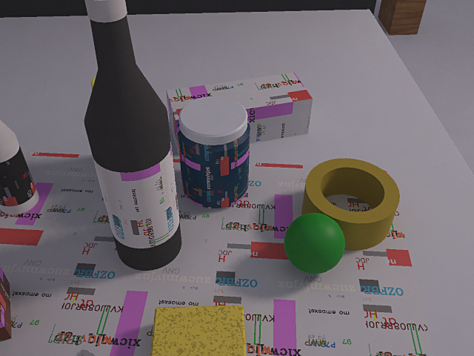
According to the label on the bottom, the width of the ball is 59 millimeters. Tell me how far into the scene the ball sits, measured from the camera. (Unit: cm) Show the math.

Actual size = 5.9 cm (given)
Opposite edges: (284, 243), (344, 243)
Size in pixels = 344 − 284 = 60 px
Focal length ≈ 480 px
Depth = focal length × actual size / size in pixels = 480 × 5.9 / 60 = 47.2 cm
